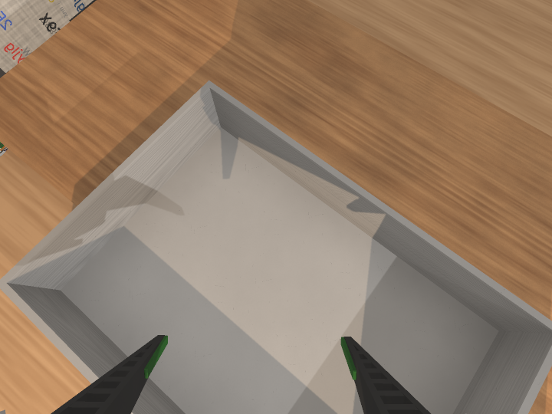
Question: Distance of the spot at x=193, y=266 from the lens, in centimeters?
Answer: ~25.8 cm

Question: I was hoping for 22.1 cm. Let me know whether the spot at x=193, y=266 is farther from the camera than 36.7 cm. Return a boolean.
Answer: False

